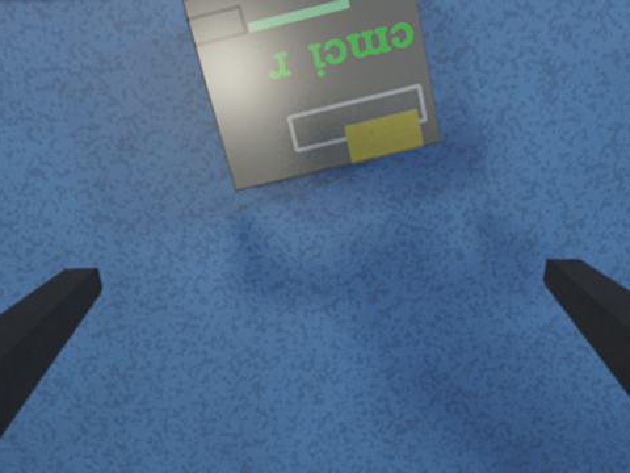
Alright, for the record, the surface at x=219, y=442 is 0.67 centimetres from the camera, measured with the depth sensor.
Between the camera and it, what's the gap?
0.67 centimetres can't be right. It looks like about 27.2 centimetres.
